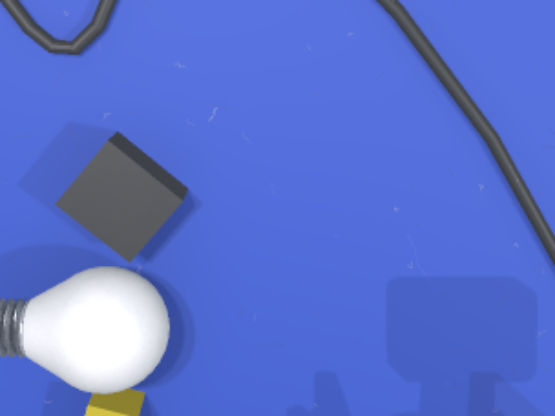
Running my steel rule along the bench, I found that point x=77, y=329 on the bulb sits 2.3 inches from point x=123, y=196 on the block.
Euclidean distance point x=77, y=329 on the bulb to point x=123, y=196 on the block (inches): 2.3
